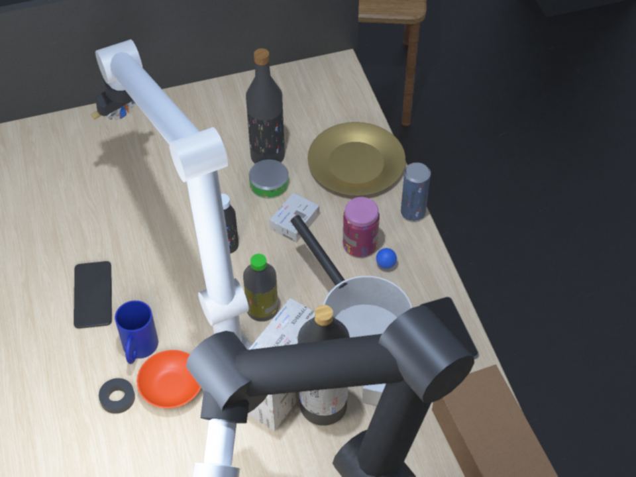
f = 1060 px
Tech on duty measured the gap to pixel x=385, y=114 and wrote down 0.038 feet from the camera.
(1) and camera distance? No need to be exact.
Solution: I think there's been a mix-up: it looks like 11 feet, not 0.038 feet.
